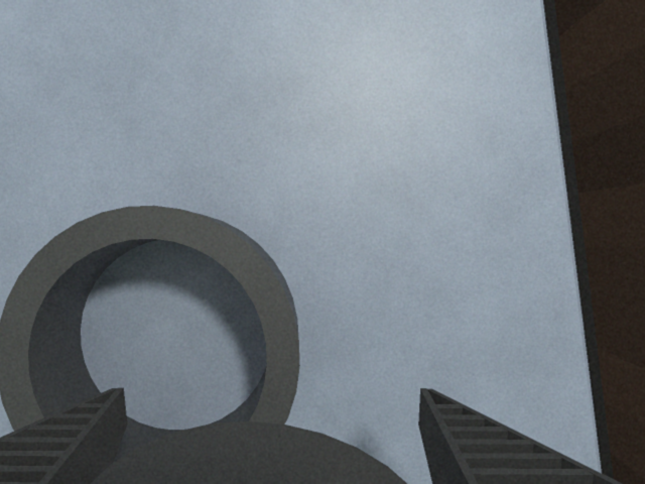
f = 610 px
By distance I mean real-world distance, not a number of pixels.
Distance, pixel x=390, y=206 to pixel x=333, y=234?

Around 0.025 m, point to point.

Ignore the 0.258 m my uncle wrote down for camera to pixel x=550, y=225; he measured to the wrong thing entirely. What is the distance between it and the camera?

I'd say 0.245 m.

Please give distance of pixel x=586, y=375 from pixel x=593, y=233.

Roughly 0.782 m.

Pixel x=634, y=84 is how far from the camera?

Depth: 0.804 m.

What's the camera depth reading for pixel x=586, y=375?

Somewhere near 0.246 m.

